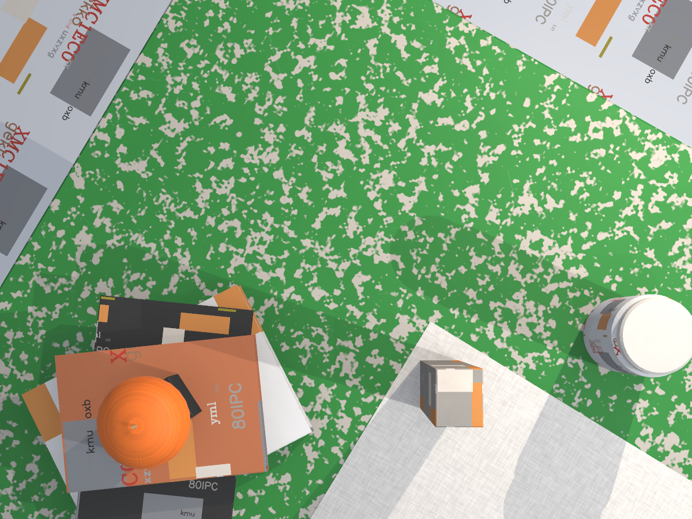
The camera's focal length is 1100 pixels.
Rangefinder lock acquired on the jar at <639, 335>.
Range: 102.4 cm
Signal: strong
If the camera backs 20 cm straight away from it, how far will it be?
122.4 cm.
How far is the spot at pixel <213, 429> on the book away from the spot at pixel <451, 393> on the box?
27.3 cm.
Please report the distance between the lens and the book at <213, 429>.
110.2 cm.
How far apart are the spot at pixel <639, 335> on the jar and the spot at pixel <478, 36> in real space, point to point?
38.3 cm.
